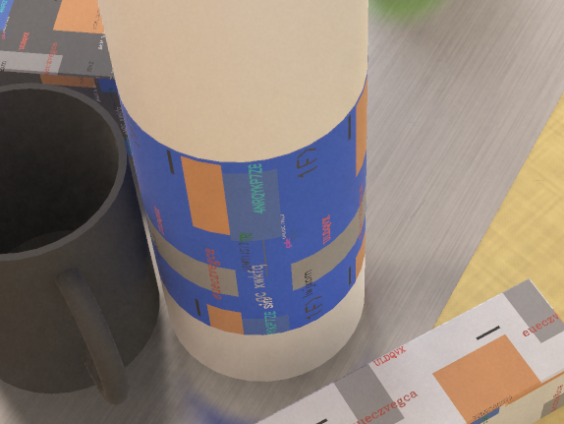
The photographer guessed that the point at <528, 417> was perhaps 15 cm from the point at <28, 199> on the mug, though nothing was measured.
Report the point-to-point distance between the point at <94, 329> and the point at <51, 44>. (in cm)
~17 cm
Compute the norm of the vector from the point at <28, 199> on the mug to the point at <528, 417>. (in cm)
~23.5 cm
